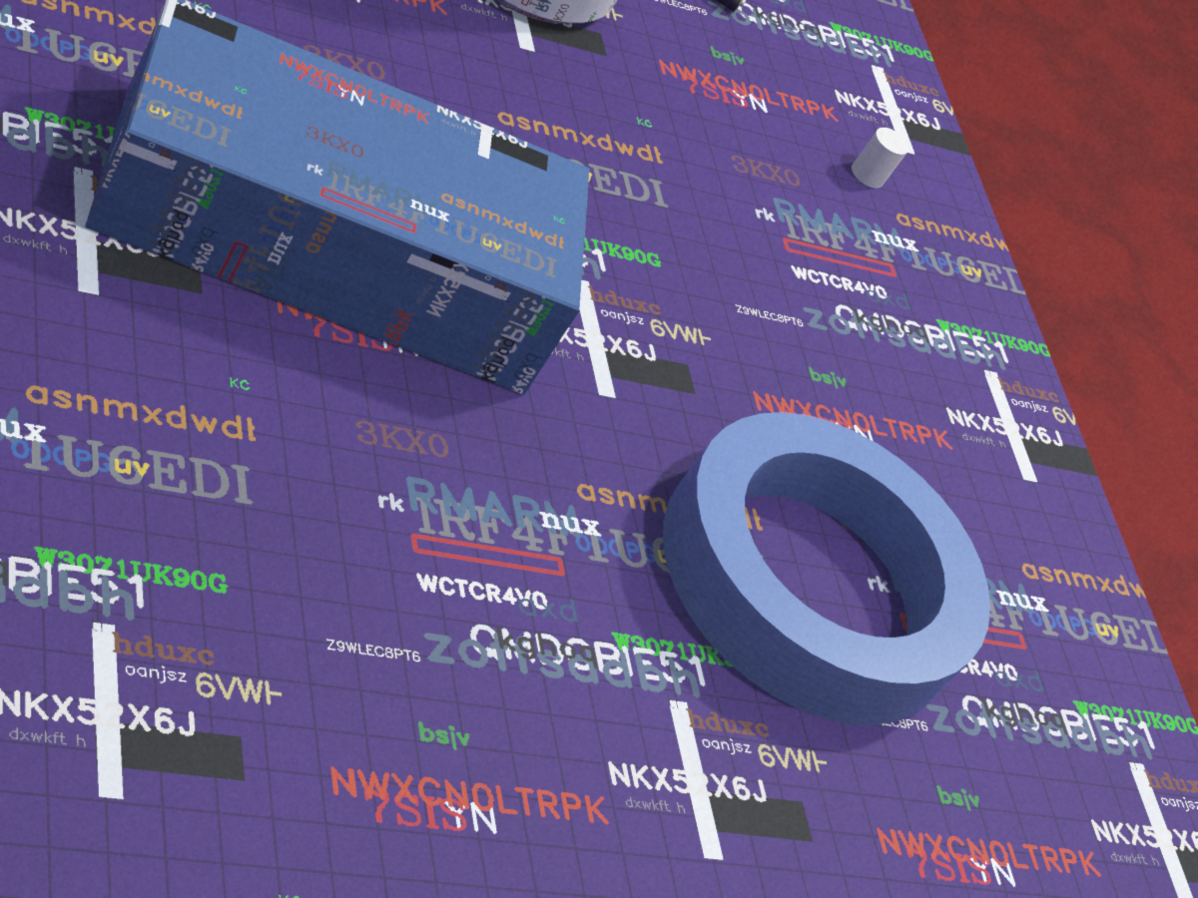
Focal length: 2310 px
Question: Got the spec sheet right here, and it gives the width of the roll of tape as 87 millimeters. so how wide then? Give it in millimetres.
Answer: 87 millimeters wide.

